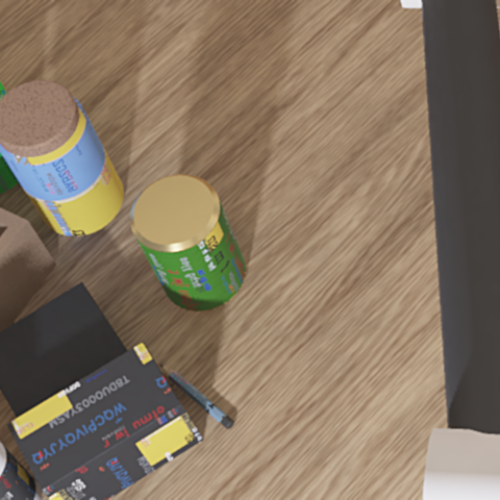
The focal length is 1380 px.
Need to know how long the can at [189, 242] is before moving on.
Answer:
close to 12.4 centimetres
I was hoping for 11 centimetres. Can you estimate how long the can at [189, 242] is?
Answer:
12.4 centimetres end to end.
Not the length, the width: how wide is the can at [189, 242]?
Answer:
The can at [189, 242]: about 7.2 centimetres.
